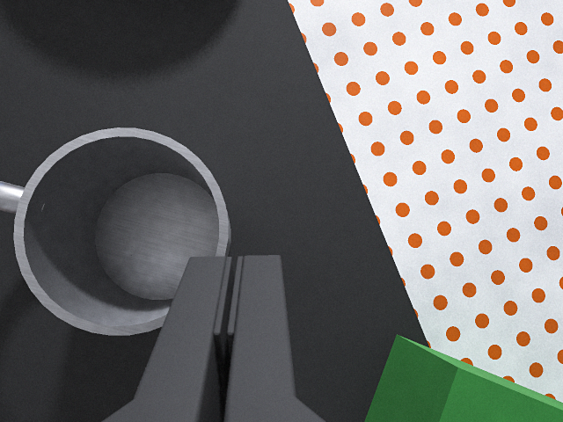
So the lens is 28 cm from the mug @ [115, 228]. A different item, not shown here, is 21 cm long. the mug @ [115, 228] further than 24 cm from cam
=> yes
